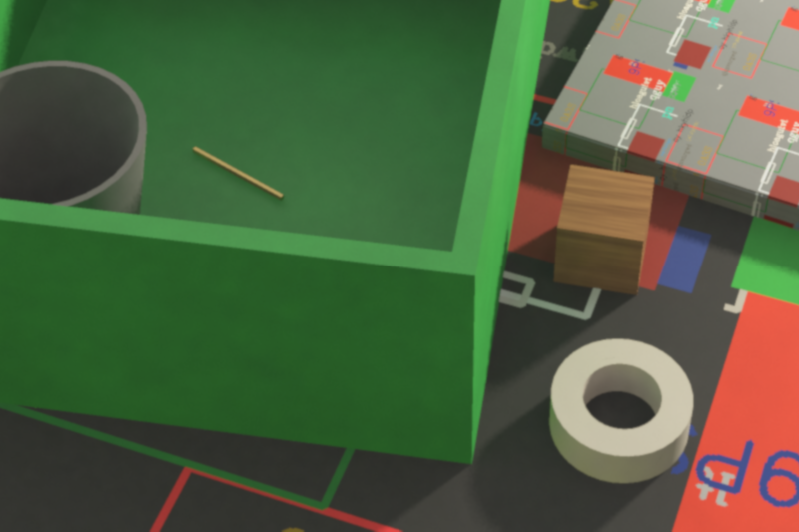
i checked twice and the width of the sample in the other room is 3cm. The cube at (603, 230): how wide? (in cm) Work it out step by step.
Distance from the camera ≈ 78.5 cm
Opposite edges: (558, 222), (647, 236)
Apparent size = √((647 - 558)² + (236 - 222)²) = 90 px
Focal length ≈ 1850 px
True size = distance from the camera · apparent size / focal length = 78.5 · 90 / 1850 = 3.8 cm
